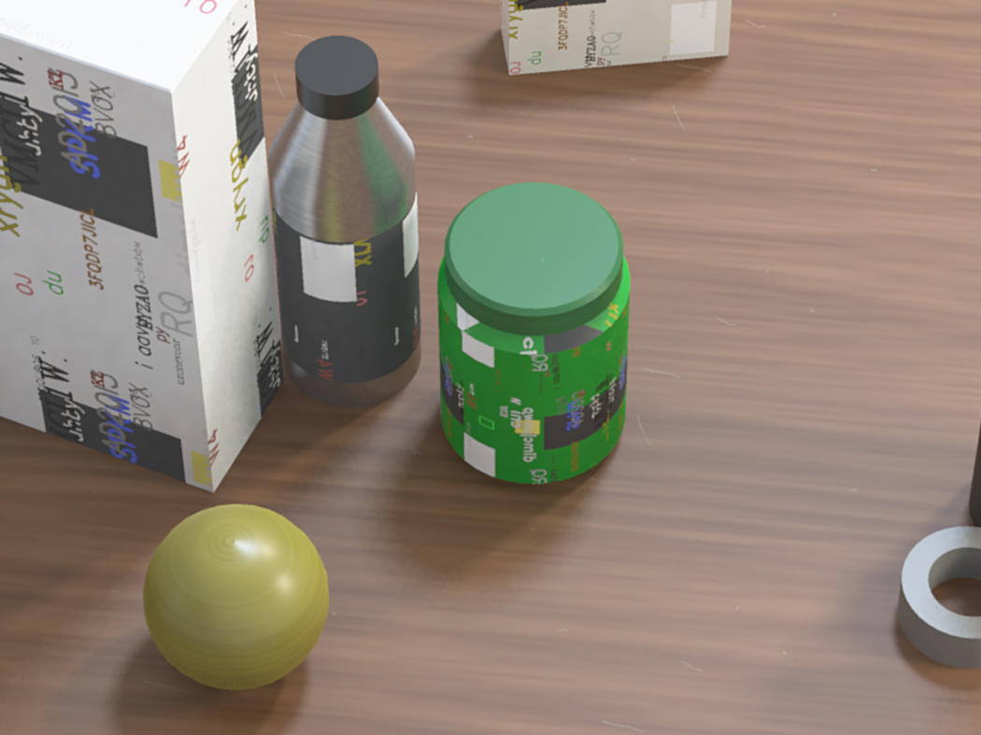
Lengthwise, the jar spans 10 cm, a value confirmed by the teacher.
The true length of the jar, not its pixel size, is 10 cm.
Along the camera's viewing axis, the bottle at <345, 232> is 115 cm out.
